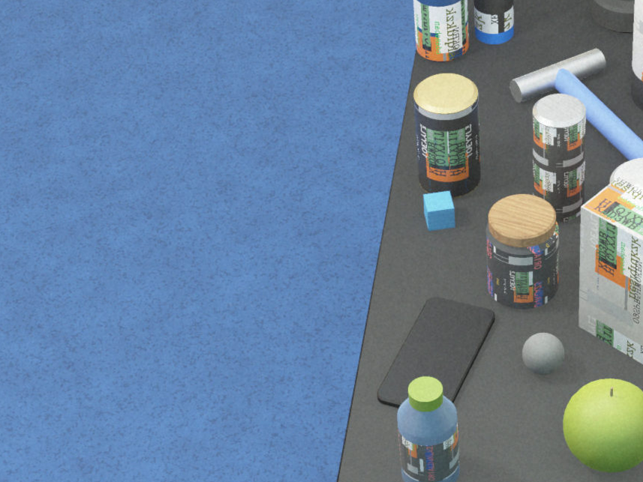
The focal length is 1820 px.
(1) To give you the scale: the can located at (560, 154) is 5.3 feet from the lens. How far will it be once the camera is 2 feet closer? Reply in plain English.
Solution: Going by the figure you gave, it's 3.3 feet.
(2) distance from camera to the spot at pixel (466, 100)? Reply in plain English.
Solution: That's 5.4 feet.
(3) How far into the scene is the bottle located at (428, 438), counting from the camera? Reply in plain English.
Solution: That's 4.6 feet.
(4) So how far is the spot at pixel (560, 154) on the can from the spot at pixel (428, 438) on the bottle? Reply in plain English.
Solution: Straight line: 1.1 feet.
